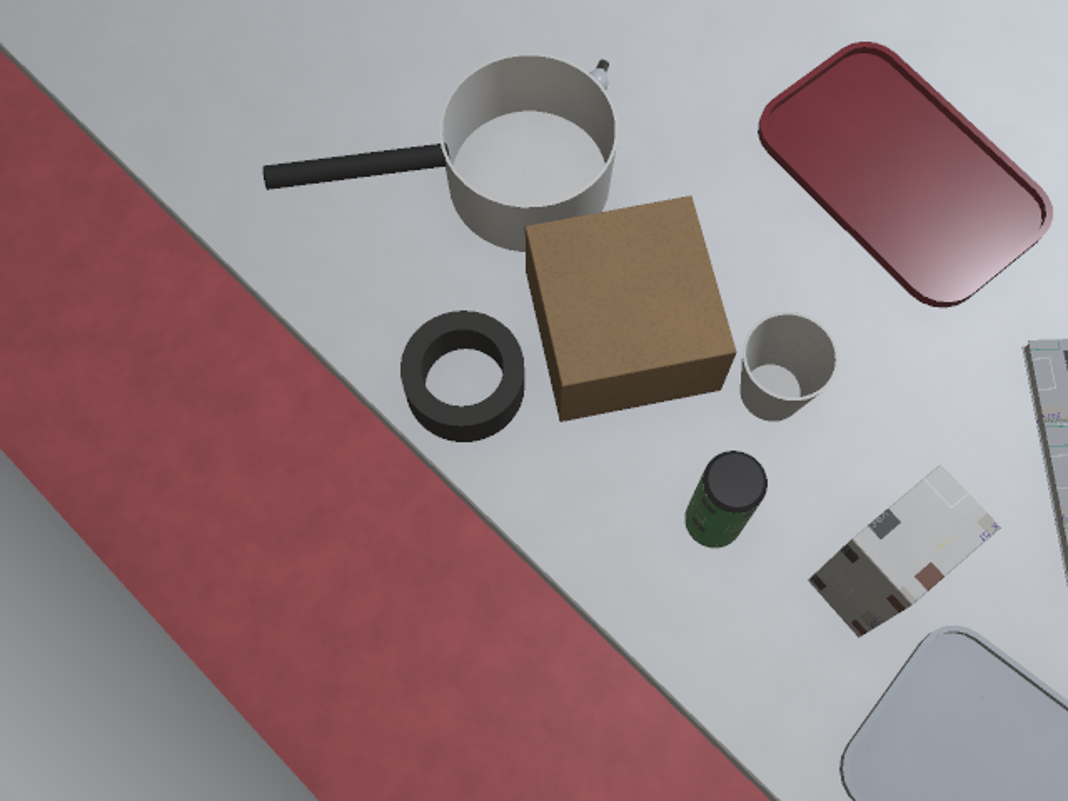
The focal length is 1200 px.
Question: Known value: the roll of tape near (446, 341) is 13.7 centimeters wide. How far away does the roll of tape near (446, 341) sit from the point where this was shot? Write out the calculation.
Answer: Real size = 13.7 cm (your figure)
Endpoints: (401, 376), (523, 376)
Size in pixels = 523 - 401 = 122 px
Depth = focal length × real size / size in pixels = 1200 × 13.7 / 122 = 134.8 cm
